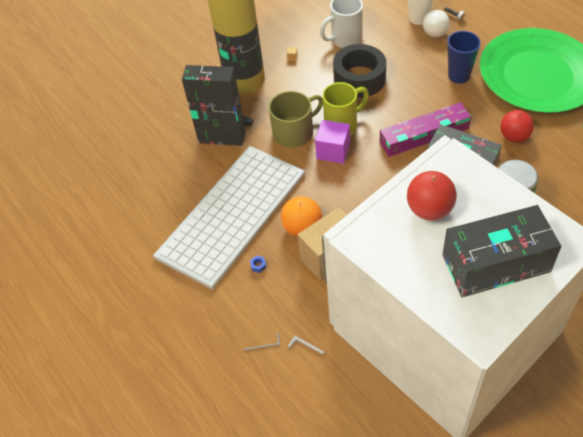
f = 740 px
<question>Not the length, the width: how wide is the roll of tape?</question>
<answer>About 0.4 feet.</answer>
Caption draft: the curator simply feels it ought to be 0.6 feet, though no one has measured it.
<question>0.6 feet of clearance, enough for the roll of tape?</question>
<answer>Yes.</answer>
